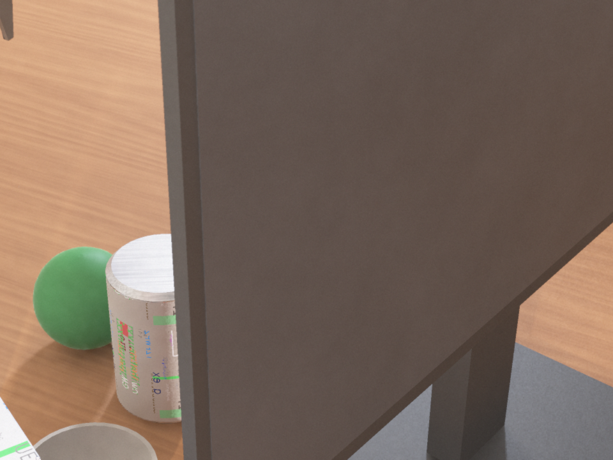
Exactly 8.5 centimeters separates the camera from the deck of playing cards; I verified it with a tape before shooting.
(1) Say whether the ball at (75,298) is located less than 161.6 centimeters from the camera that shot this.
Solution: yes
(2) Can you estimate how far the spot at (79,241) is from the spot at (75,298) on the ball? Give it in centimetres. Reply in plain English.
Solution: They're about 16.9 centimeters apart.
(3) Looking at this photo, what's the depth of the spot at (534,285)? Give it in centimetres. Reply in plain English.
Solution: 78.4 centimeters or so.
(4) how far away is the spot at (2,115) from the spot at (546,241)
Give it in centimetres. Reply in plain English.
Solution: Estimated: 63.7 centimeters.
